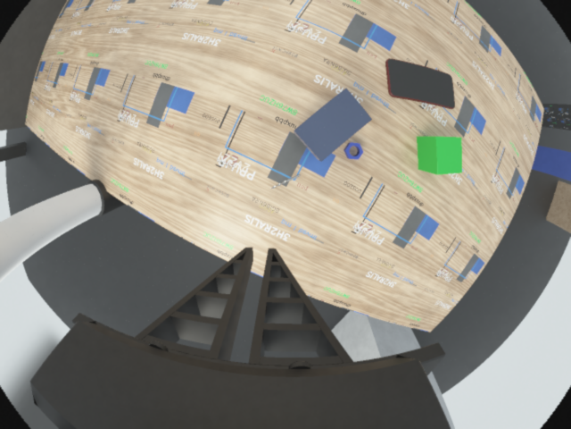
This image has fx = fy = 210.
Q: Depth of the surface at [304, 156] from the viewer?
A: Approx. 31.6 centimetres.
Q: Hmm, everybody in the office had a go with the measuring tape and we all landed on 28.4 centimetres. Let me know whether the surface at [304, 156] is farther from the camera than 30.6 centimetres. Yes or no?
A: No.
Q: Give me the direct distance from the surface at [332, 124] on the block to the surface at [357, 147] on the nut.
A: Approx. 6.6 centimetres.
